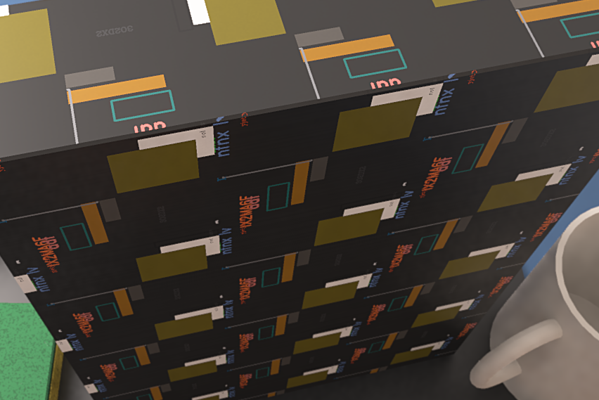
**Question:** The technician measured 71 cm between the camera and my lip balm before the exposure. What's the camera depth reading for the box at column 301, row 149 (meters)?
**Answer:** 0.218m.

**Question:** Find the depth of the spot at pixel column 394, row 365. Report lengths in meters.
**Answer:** 0.459m.

